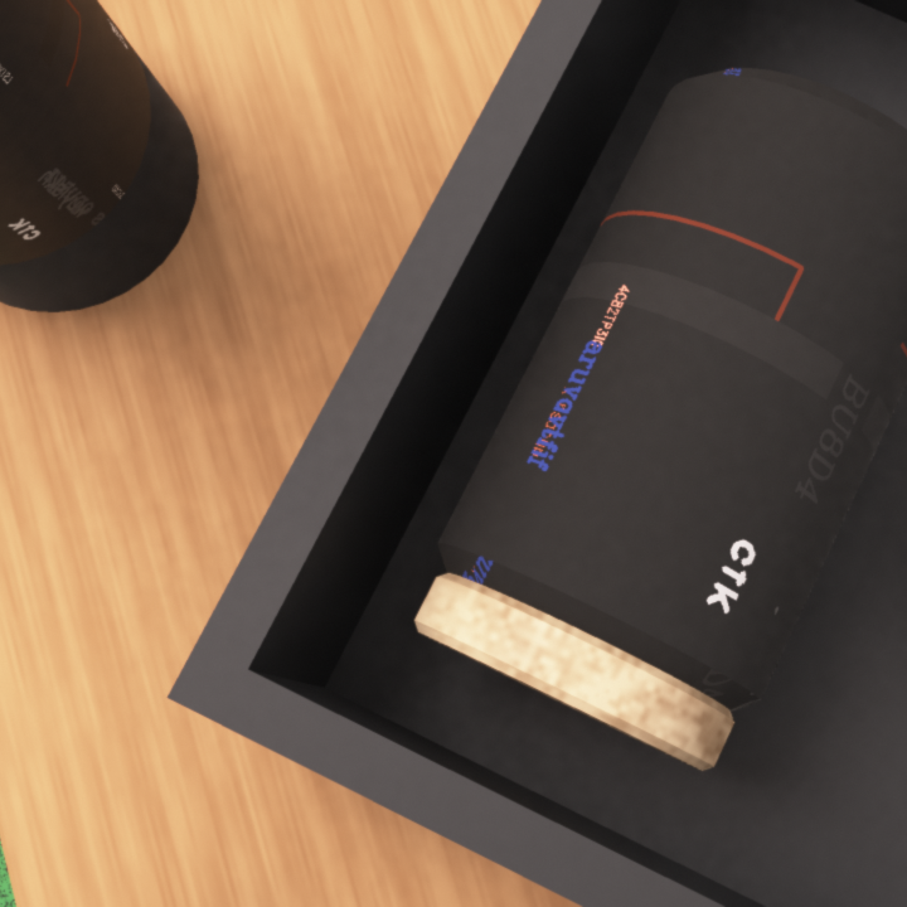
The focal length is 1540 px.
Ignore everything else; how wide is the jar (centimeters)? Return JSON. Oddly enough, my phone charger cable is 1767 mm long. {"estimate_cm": 7.9}
